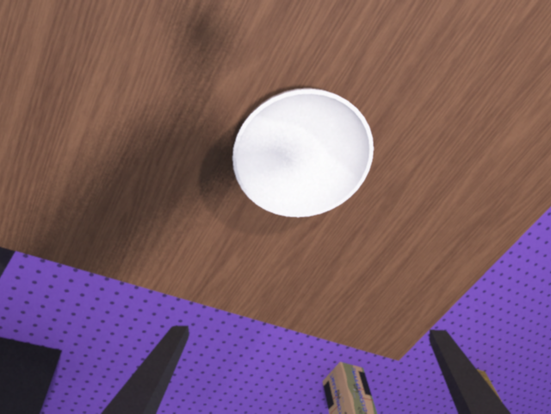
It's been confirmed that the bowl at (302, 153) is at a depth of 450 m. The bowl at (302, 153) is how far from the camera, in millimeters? It looks closer to 449 mm, so I'd double-check that 450 m.
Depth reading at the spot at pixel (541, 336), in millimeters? about 2006 mm
